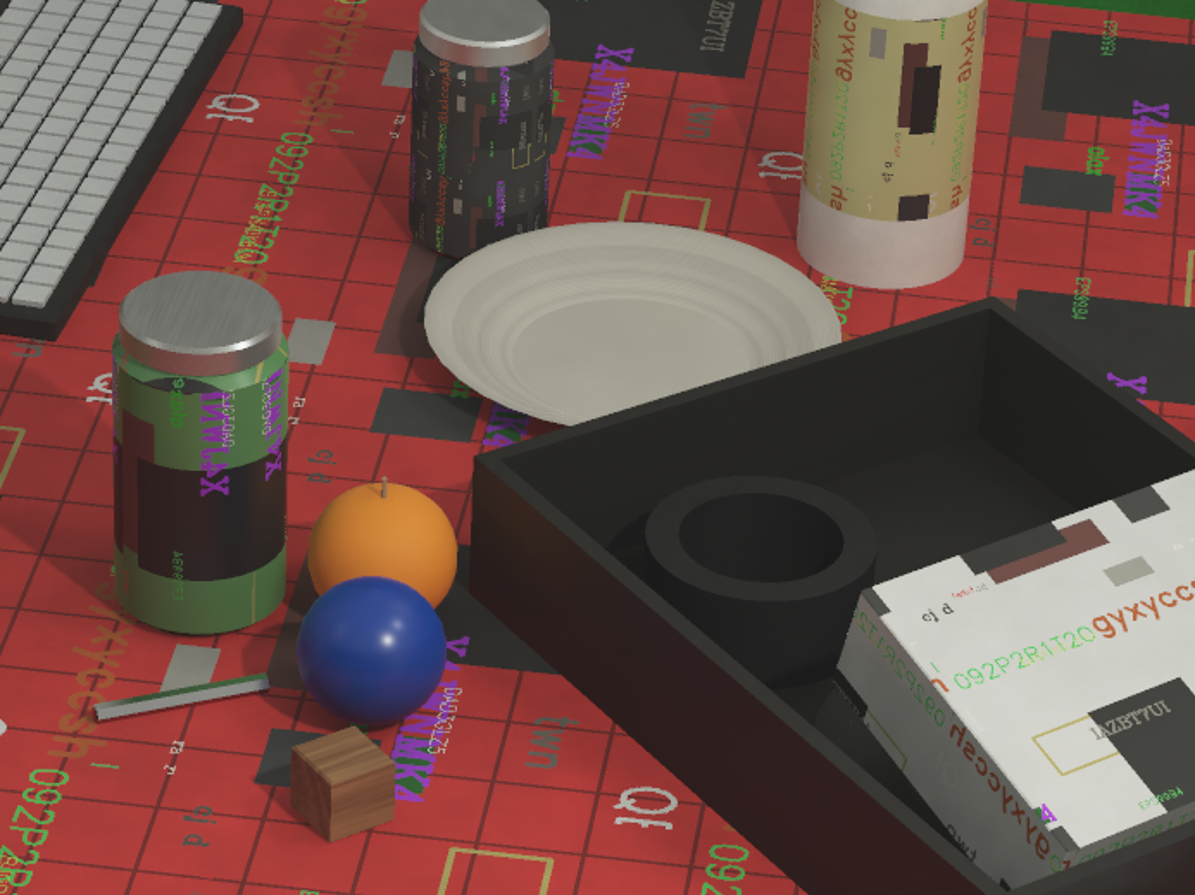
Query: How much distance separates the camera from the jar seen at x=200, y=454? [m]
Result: 2.27 m.
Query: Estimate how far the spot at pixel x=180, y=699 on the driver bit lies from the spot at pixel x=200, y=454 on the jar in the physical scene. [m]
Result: 0.11 m.
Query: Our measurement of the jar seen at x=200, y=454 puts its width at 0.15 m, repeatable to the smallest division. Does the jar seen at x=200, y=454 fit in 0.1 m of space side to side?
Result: No.
